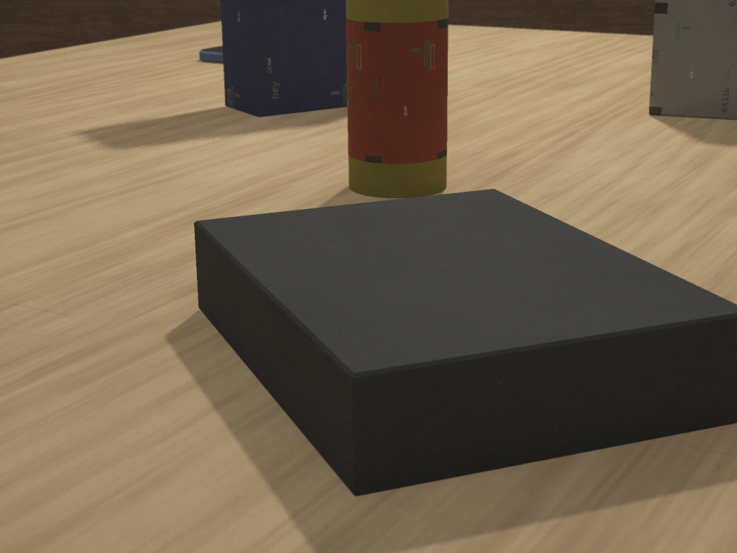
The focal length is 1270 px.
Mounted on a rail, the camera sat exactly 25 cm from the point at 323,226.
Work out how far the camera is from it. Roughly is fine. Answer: You said it's 25 cm.
